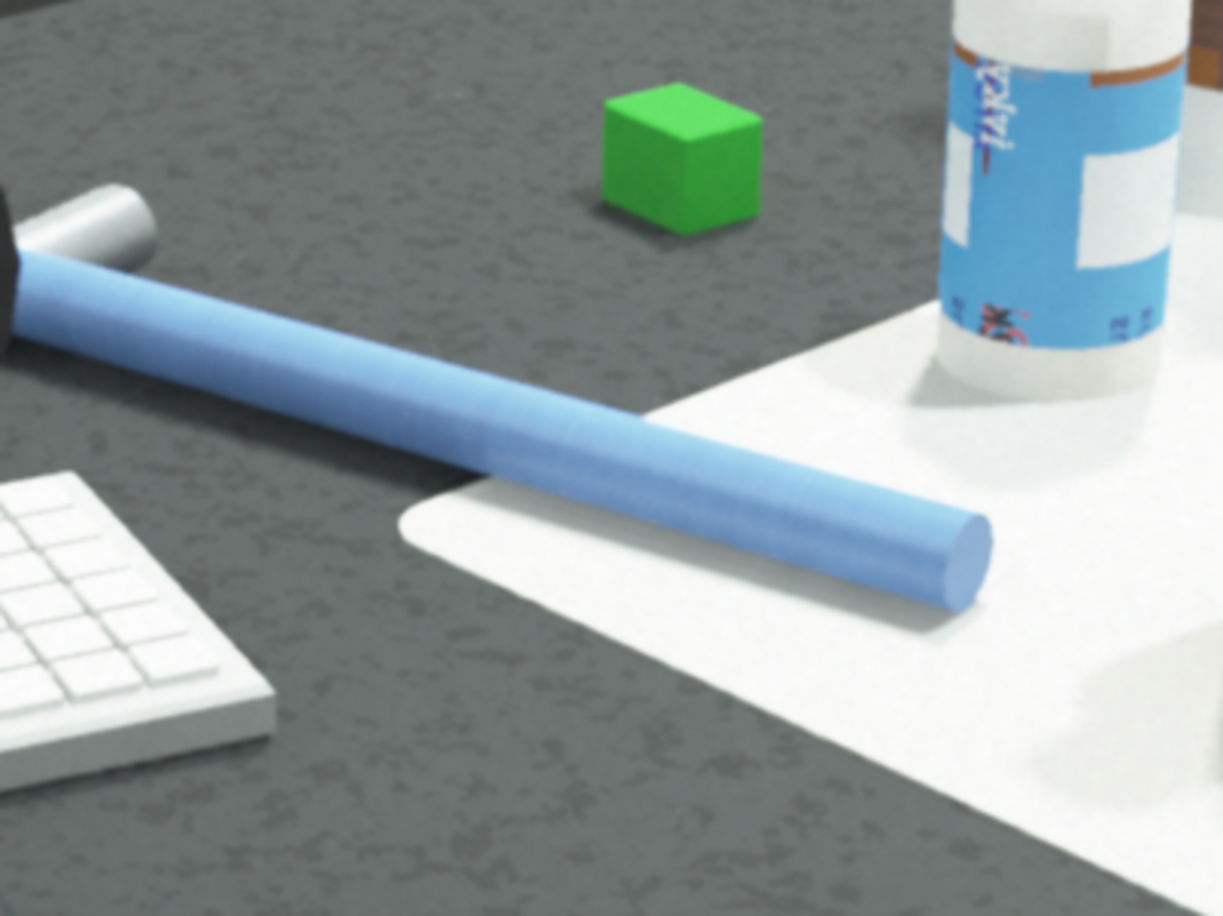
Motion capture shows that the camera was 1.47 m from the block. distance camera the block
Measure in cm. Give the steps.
Distance from the camera ≈ 147.0 cm (from the question)
No estimate is needed, so the answer is 147.0 cm.
